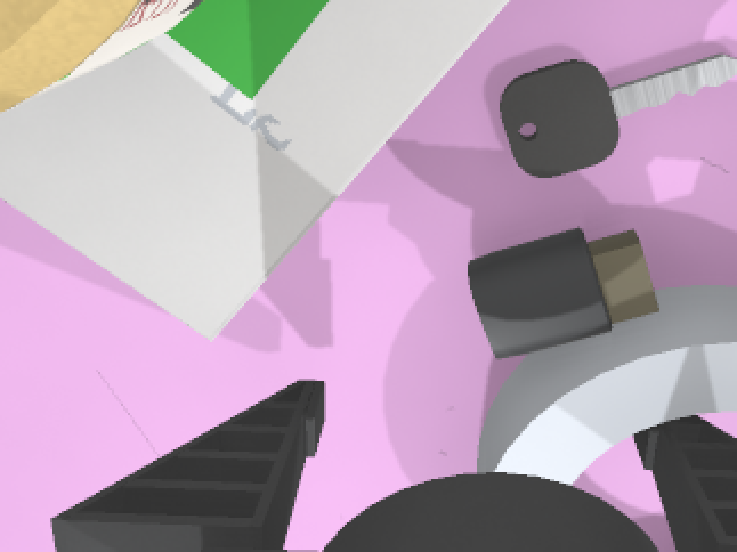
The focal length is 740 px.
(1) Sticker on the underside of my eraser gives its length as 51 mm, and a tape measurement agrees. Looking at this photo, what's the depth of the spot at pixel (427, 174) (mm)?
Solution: Looks like 166 mm.
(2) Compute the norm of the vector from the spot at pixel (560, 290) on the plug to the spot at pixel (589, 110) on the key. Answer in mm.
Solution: Roughly 39 mm in a straight line.
